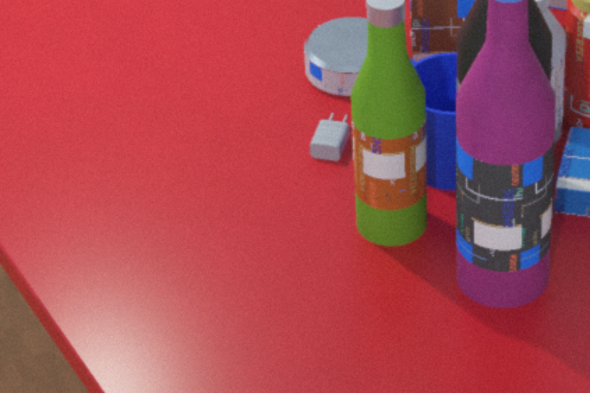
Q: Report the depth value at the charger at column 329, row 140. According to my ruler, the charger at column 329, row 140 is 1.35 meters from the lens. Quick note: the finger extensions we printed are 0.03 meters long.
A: Using the given value, 1.35 meters.
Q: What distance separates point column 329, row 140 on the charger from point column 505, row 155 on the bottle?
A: It comes to 0.22 meters.
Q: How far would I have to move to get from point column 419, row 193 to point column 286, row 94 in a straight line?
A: 0.18 meters
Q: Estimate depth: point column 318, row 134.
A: Depth: 1.36 meters.
